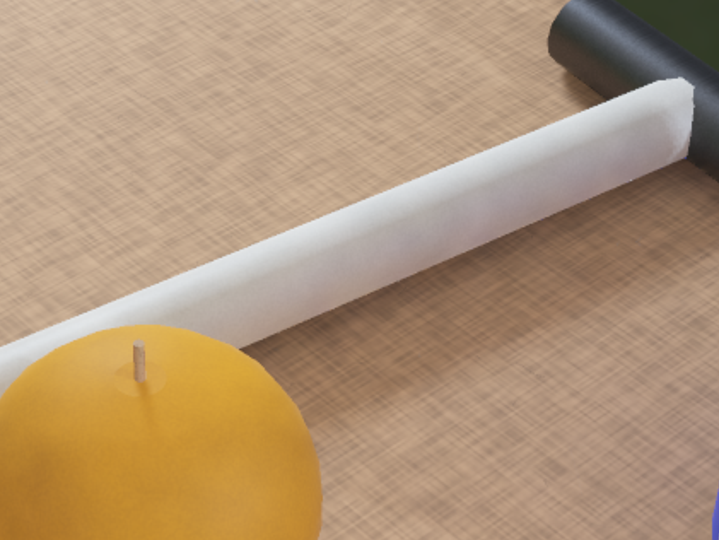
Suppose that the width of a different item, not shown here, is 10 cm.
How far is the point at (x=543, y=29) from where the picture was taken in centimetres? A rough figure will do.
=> 70 cm
